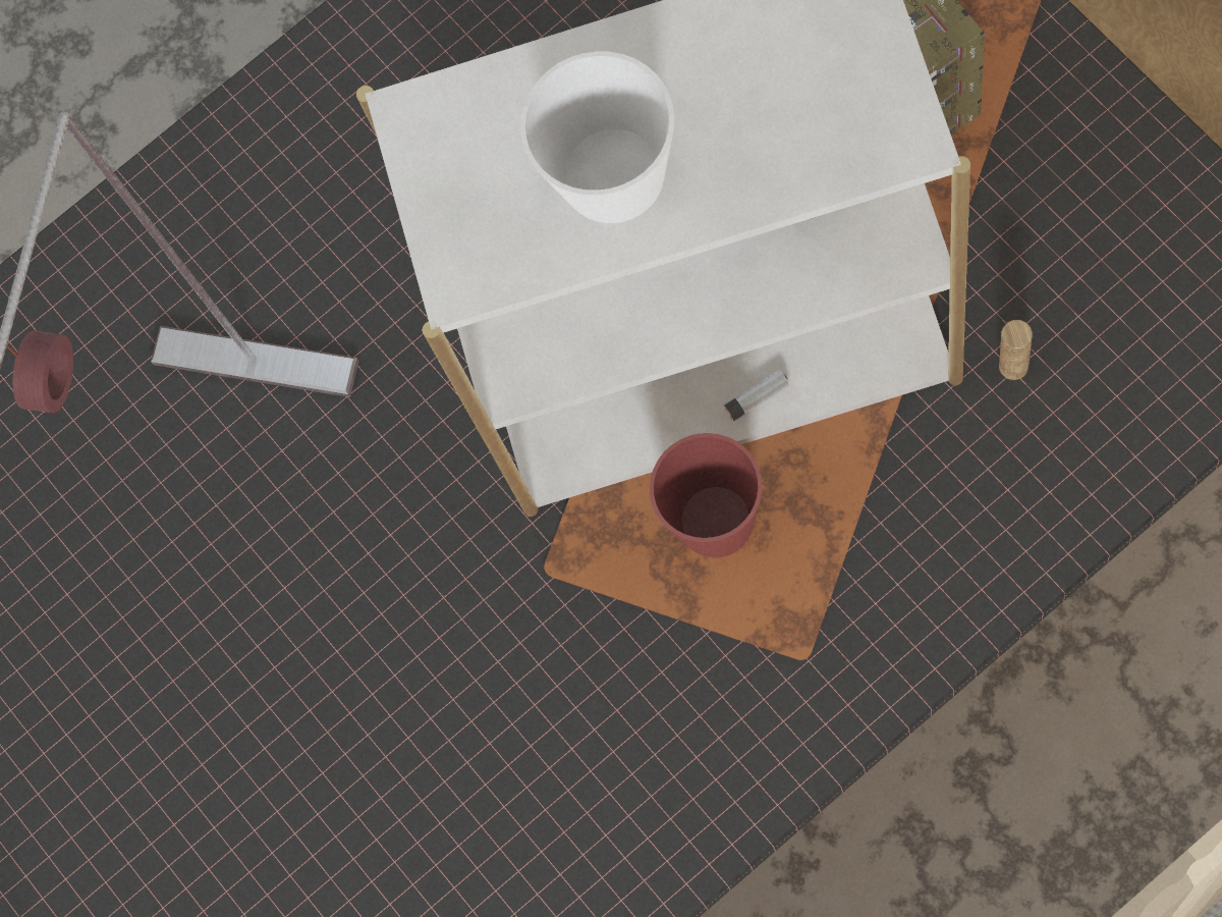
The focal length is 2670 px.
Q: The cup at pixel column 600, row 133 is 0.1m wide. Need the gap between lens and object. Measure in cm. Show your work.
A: True span = 10.0 cm (from the question)
Opposite edges: (546, 72), (661, 187)
Span in the image = √((661 - 546)² + (187 - 72)²) = 163 px
Distance from the camera = focal length · true span / span in the image = 2670 · 10.0 / 163 = 163.8 cm
